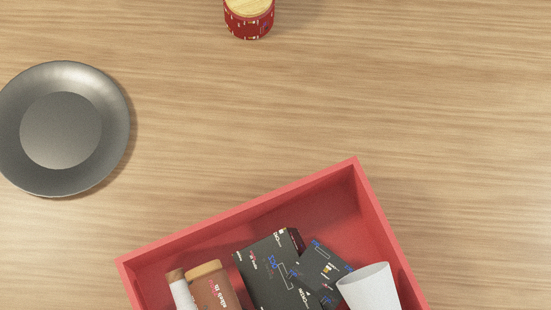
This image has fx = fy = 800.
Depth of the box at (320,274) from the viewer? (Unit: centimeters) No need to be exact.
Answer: Roughly 120 cm from the viewpoint.
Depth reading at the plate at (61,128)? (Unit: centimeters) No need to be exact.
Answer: Its depth is about 136 cm.
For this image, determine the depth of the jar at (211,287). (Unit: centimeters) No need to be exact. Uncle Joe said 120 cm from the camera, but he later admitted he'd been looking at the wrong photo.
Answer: It's about 117 cm away.
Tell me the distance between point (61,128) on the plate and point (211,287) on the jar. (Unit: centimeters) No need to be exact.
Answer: About 41 cm, straight-line.
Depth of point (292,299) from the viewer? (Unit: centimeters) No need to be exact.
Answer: Roughly 121 cm from the viewpoint.
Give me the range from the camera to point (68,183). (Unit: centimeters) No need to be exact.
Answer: The depth is 132 cm.
